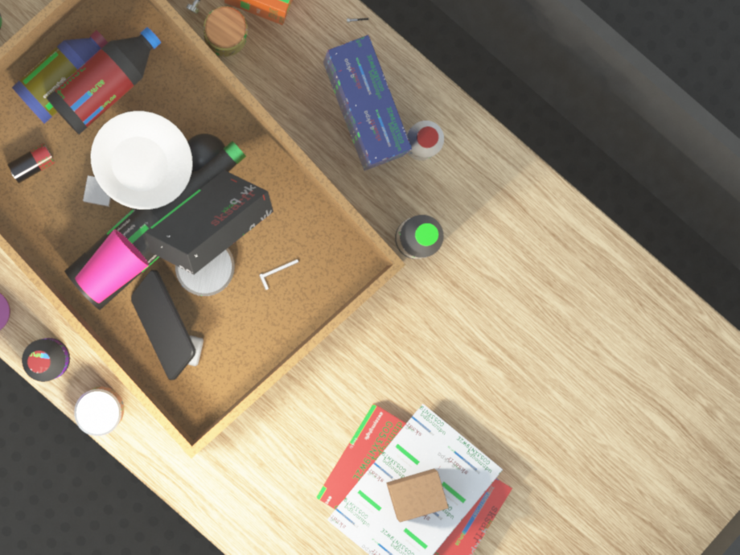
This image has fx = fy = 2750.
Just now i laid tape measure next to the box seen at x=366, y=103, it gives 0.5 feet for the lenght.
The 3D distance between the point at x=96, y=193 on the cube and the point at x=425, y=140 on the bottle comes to 1.4 feet.
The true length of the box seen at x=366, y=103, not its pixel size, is 0.5 feet.
